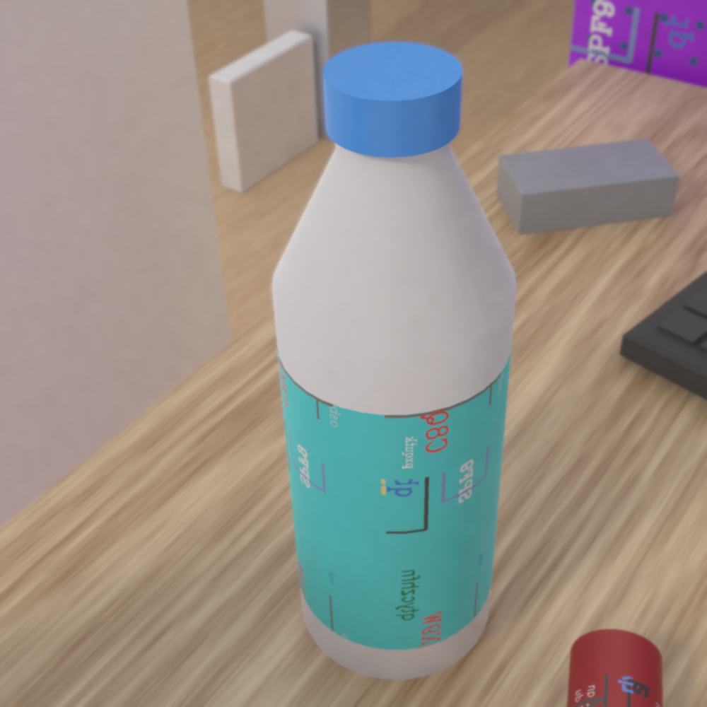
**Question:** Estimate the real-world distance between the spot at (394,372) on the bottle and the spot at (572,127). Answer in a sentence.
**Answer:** The segment joining the spot at (394,372) on the bottle and the spot at (572,127) has a length of 38.9 cm.

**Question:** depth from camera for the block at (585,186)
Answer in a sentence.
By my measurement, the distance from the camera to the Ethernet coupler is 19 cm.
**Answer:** Relative to the camera, the block at (585,186) sits at a depth of 49.5 cm.

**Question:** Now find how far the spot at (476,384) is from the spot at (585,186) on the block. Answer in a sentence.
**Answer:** Going straight from the spot at (585,186) on the block to the spot at (476,384) covers 26.9 cm.

